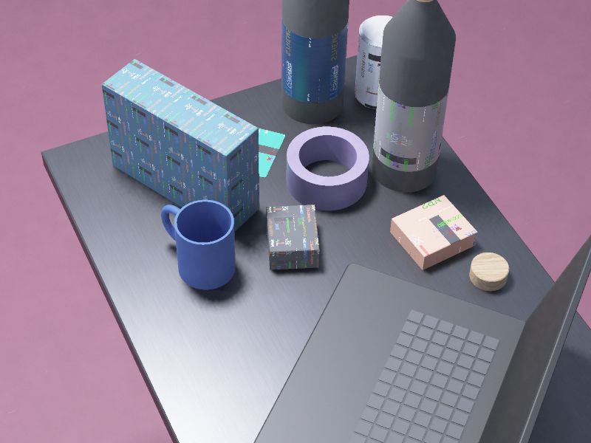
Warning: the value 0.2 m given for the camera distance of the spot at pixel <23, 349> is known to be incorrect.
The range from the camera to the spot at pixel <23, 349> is 2.42 m.
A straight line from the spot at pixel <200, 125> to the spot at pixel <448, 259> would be 0.35 m long.
